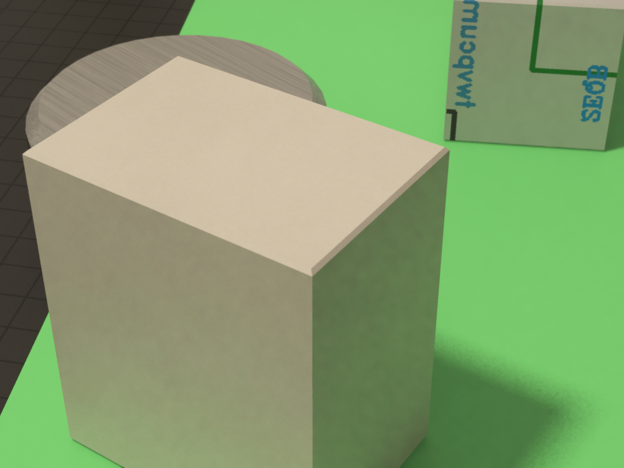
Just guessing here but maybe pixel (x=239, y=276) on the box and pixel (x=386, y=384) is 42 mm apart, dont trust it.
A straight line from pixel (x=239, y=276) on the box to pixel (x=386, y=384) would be 51 mm long.
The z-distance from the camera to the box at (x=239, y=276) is 218 mm.
